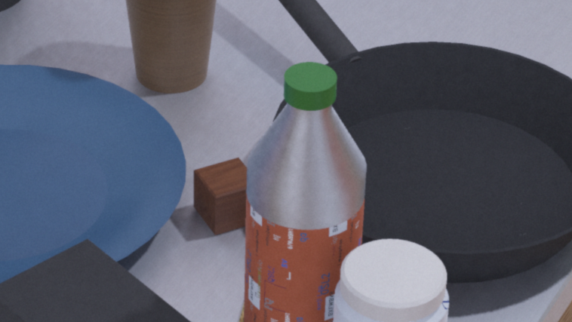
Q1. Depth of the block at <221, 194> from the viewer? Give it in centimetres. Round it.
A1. 134 centimeters

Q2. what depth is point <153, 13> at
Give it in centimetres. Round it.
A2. 144 centimeters

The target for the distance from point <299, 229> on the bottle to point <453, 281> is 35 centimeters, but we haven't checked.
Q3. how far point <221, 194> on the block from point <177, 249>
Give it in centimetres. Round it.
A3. 5 centimeters

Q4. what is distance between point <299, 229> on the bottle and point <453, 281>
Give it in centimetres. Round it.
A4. 19 centimeters

